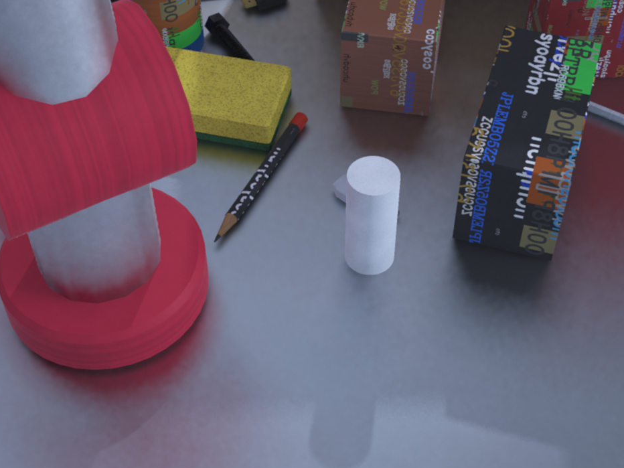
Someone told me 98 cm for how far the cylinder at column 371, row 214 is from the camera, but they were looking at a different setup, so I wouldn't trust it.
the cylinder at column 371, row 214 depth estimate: 68.8 cm
